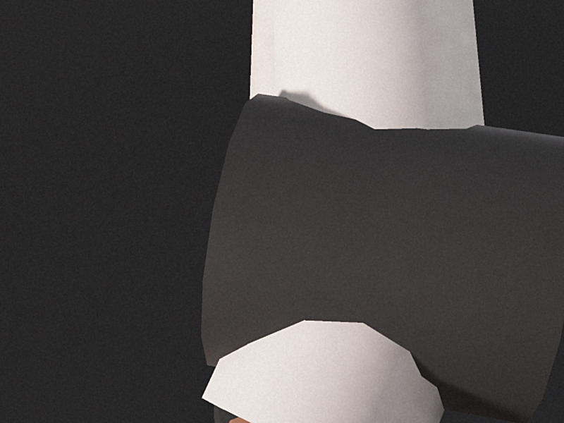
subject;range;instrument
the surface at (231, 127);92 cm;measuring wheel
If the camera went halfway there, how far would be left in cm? 46 cm
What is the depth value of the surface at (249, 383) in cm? about 21.6 cm
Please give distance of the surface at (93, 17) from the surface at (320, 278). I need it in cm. about 93.8 cm
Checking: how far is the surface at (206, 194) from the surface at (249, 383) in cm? about 63.2 cm
